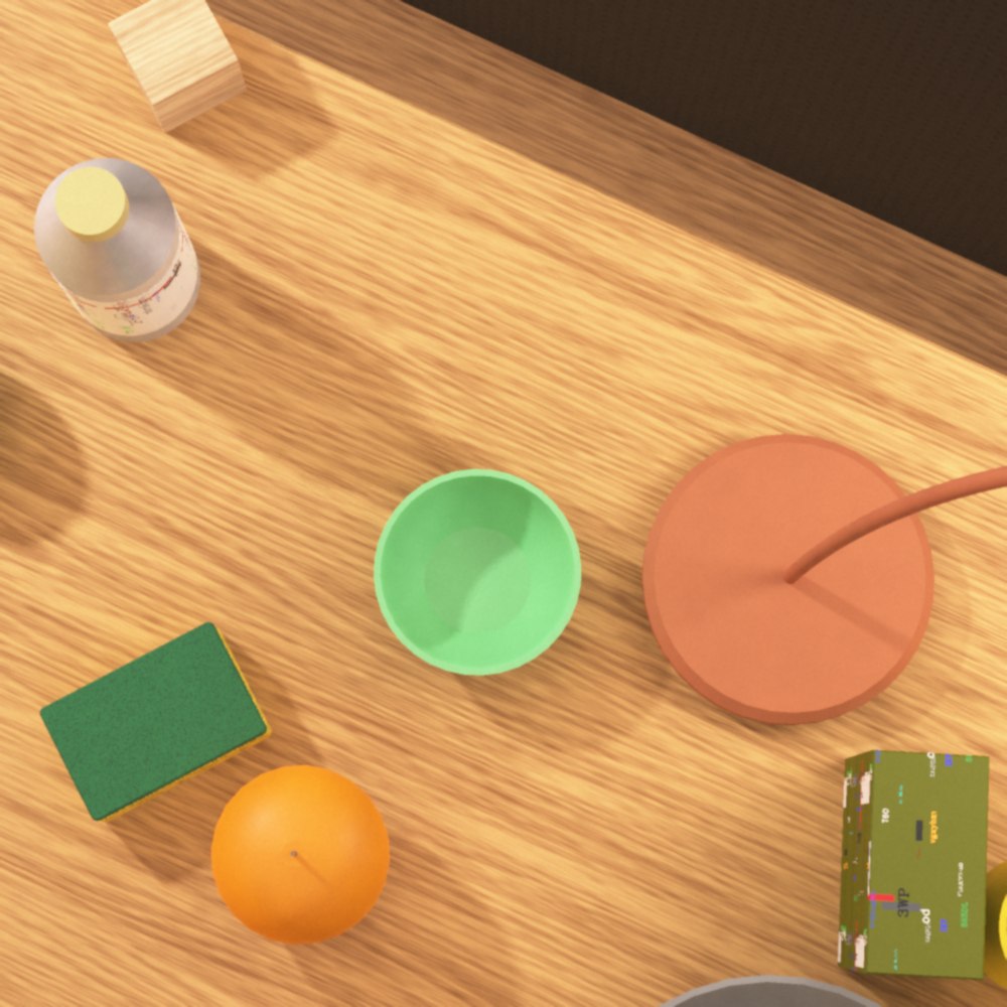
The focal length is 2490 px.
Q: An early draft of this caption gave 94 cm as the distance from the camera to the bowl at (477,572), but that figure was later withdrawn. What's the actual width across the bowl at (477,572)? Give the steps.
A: Distance ≈ 114.9 cm
Edges: (374, 571), (580, 571)
Apparent size = 580 − 374 = 206 px
True size = distance × apparent size / focal length = 114.9 × 206 / 2490 = 9.5 cm
